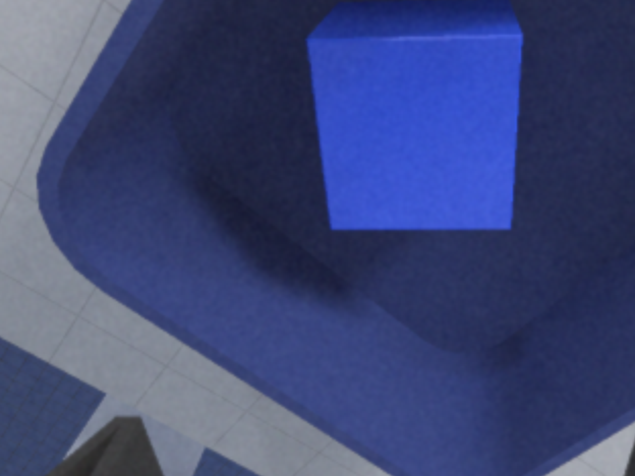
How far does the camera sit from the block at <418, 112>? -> Roughly 5.8 inches.
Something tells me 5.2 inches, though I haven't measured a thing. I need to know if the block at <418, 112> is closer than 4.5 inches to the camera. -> No.
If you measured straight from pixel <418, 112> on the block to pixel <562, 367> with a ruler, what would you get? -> Roughly 3.9 inches.
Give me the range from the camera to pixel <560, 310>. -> Roughly 8.3 inches.
